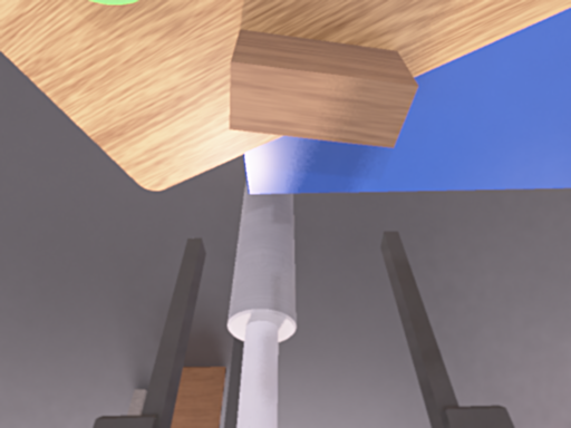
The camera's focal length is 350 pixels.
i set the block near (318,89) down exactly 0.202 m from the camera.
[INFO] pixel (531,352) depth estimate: 2.315 m
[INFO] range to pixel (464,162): 0.303 m
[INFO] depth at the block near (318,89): 0.202 m
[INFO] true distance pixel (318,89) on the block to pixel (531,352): 2.817 m
